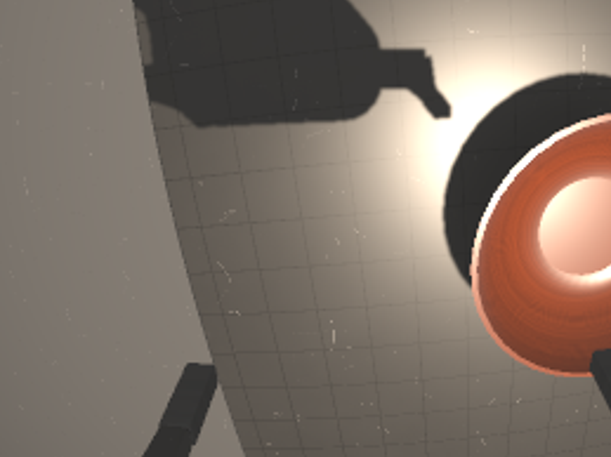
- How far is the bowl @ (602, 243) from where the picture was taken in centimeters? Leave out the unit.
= 27.6
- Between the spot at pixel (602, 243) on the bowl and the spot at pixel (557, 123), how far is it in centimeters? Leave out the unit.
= 7.8
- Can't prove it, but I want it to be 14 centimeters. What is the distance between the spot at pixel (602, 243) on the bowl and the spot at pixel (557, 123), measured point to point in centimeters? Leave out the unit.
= 7.8
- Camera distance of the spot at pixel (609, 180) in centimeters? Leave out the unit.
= 26.1
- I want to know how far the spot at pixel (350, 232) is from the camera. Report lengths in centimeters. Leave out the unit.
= 29.9
